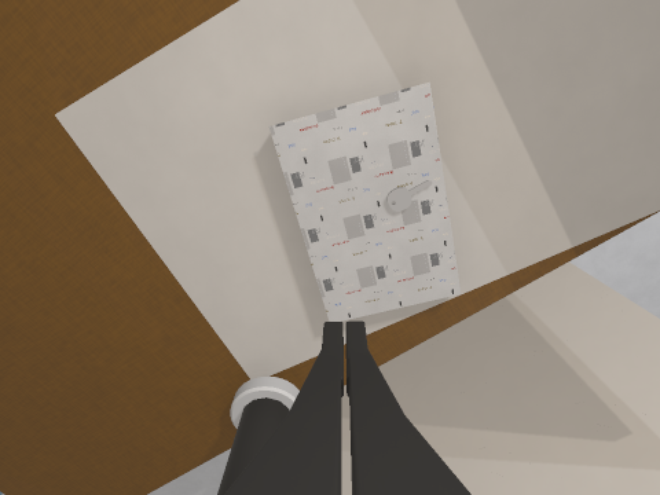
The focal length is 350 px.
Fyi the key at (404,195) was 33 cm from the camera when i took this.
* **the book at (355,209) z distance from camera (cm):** 33.8
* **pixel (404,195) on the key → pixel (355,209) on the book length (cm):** 4.9
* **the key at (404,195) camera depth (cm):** 33
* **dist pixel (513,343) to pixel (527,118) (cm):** 58.8
